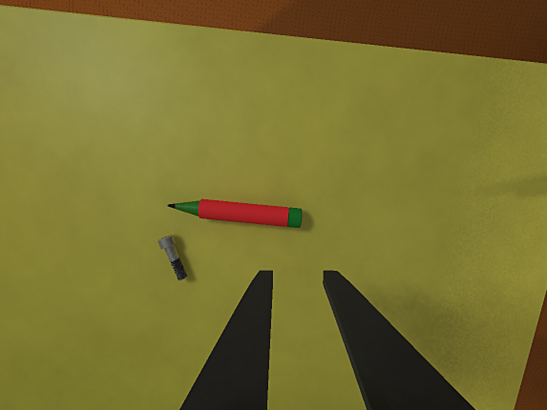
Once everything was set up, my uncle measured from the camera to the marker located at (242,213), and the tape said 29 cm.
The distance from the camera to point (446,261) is 31 cm.
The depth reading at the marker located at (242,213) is 29 cm.
